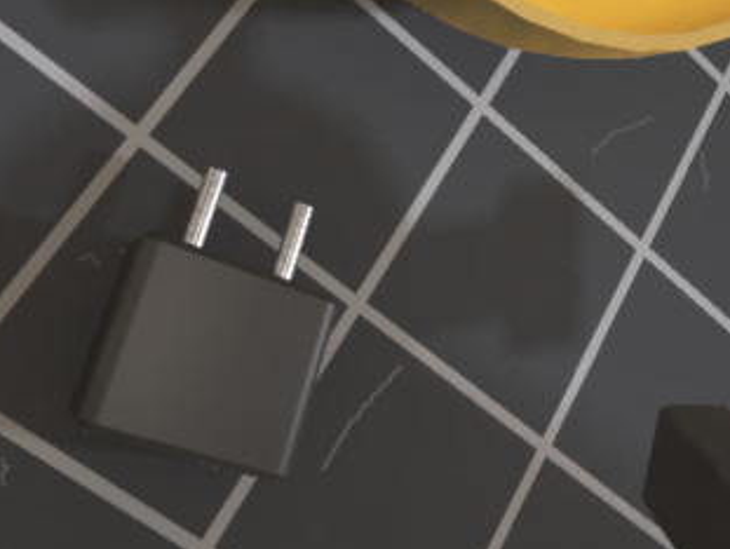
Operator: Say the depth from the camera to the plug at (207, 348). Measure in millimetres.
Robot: Around 134 mm.
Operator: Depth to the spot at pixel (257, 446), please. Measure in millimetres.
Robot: Around 137 mm.
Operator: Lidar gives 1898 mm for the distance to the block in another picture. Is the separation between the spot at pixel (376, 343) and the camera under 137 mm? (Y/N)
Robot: N.
